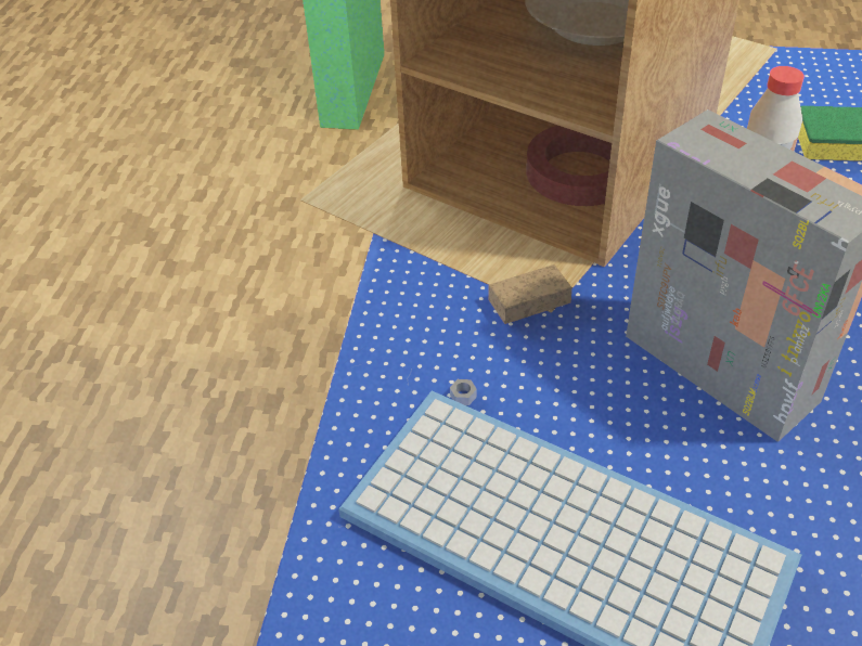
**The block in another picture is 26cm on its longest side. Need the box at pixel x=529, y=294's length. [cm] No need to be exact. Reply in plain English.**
The longest visible dimension of the box at pixel x=529, y=294 is 7cm.

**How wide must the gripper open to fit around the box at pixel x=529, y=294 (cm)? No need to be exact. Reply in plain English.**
Measured across, the box at pixel x=529, y=294 comes to 4cm.

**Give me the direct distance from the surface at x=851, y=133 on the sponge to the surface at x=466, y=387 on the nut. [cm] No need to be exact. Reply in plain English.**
The distance from the surface at x=851, y=133 on the sponge to the surface at x=466, y=387 on the nut is 52cm.

